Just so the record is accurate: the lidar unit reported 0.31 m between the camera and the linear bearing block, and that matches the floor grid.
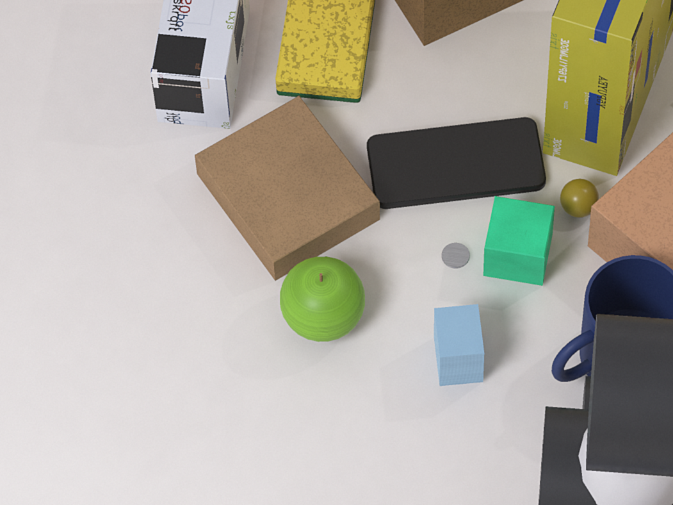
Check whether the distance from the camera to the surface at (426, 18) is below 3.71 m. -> yes
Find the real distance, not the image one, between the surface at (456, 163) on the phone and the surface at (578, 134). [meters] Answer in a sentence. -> Measured point to point, the surface at (456, 163) on the phone and the surface at (578, 134) are 0.11 m apart.
